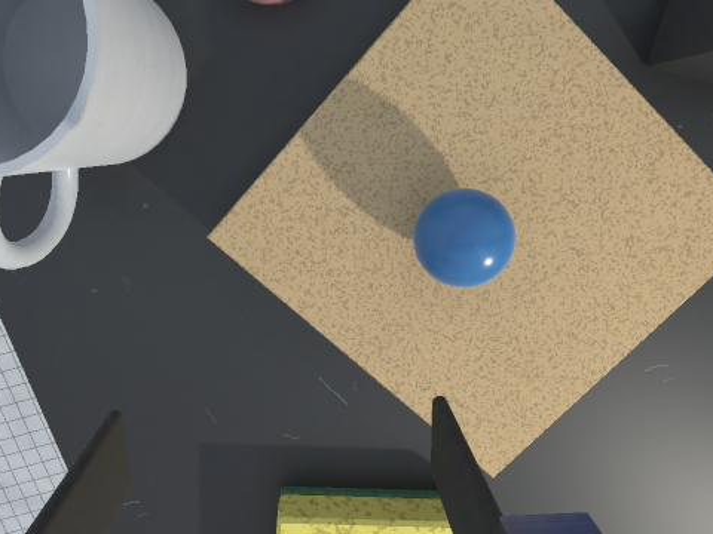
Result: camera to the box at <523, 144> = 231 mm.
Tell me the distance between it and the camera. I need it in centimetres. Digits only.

23.1

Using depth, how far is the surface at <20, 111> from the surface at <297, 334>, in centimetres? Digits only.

16.4

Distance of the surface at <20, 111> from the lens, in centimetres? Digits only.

23.1

